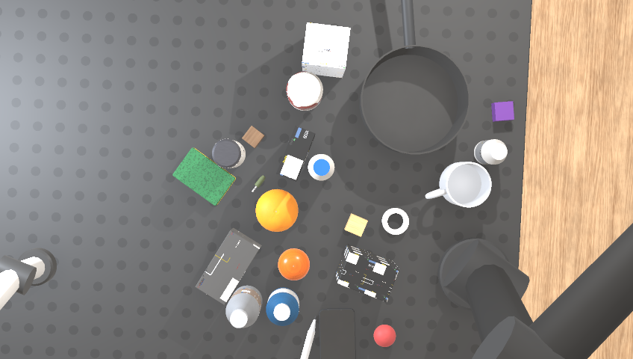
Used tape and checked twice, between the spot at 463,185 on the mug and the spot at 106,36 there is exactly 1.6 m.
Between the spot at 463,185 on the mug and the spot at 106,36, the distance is 1.6 m.
